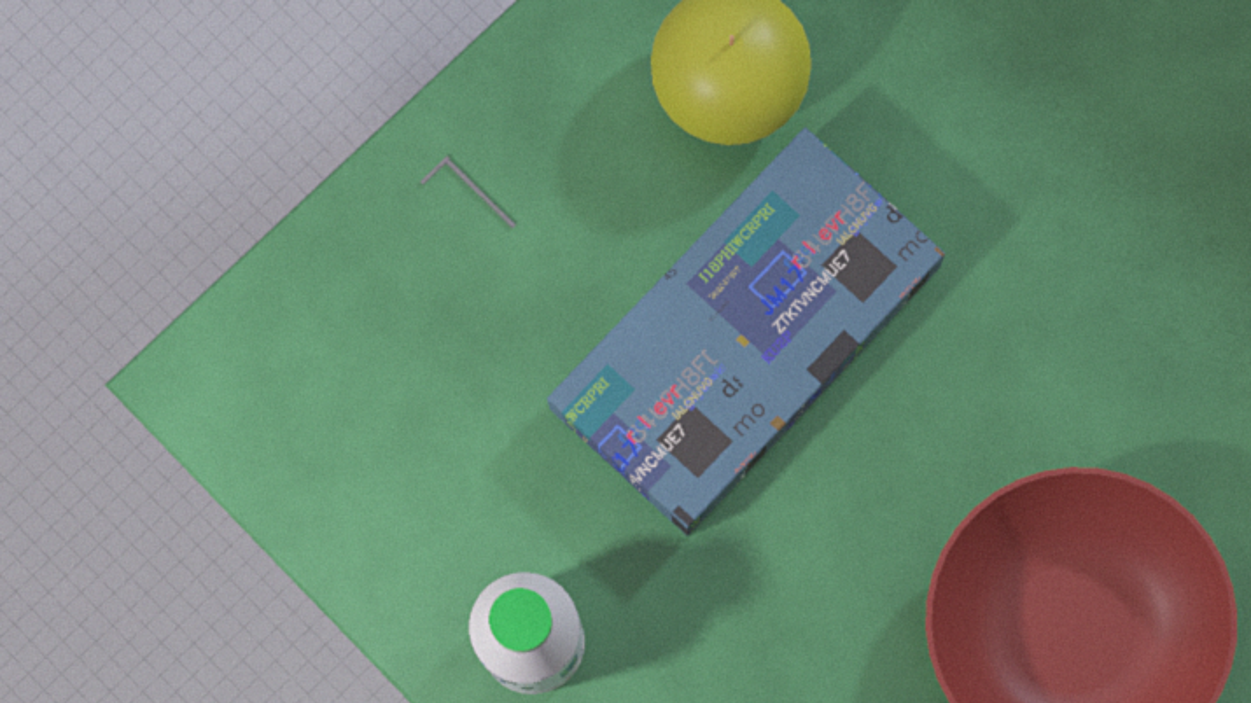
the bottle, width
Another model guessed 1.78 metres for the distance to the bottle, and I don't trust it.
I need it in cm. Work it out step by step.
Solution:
Depth ≈ 149.5 cm
Opposite edges: (480, 656), (574, 610)
Span in the image = √((574 − 480)² + (656 − 610)²) = 105 px
Focal length ≈ 3110 px
Actual span = depth × span in the image / focal length = 149.5 × 105 / 3110 = 5.0 cm
